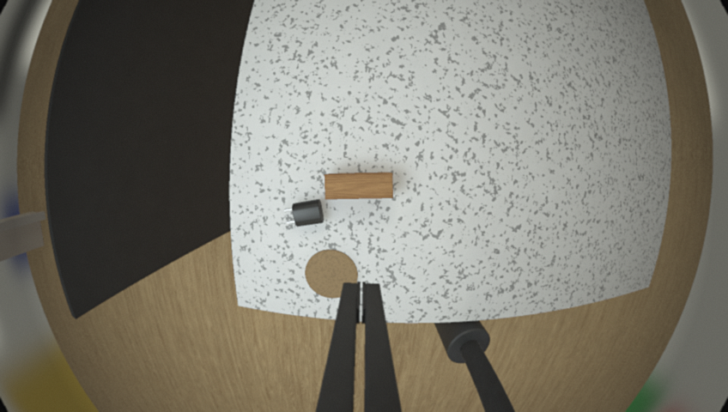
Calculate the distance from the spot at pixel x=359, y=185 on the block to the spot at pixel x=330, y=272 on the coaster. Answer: Close to 15.6 centimeters.
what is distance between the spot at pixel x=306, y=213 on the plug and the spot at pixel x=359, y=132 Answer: 14.1 centimeters or so.
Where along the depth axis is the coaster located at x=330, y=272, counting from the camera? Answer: Its depth is about 39.8 centimeters.
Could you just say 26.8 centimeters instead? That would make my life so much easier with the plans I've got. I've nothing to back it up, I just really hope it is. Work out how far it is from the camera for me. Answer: Around 39.8 centimeters.
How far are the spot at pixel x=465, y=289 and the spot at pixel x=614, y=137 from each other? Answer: The distance is about 48.6 centimeters.
